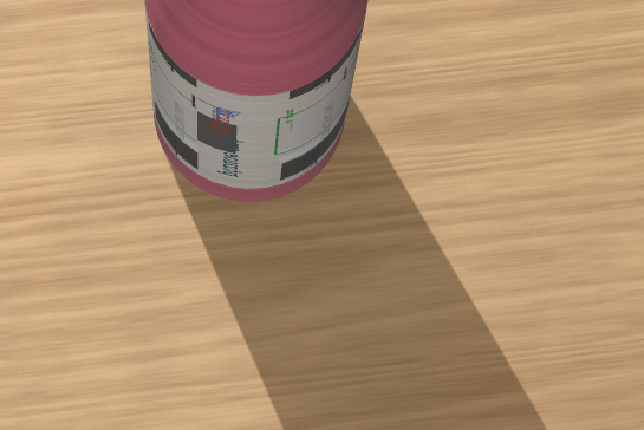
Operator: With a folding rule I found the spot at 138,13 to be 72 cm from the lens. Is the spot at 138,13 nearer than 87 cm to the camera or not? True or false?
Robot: True.
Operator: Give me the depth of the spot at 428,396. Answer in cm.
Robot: The camera is separated from the spot at 428,396 by 69 cm.
